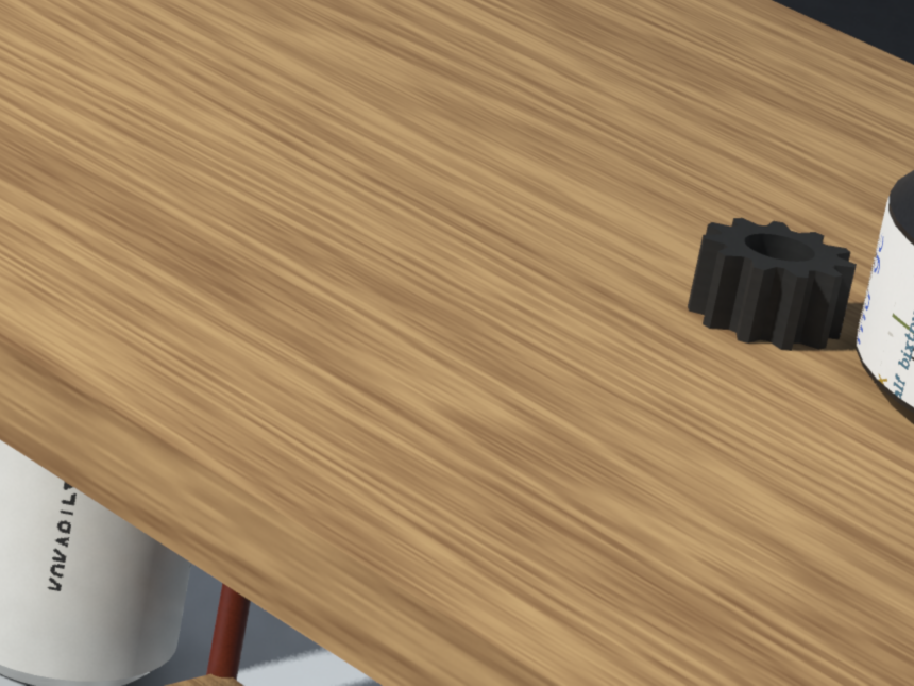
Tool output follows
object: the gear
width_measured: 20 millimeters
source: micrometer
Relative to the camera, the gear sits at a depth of 526 millimeters.
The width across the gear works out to 20 millimeters.
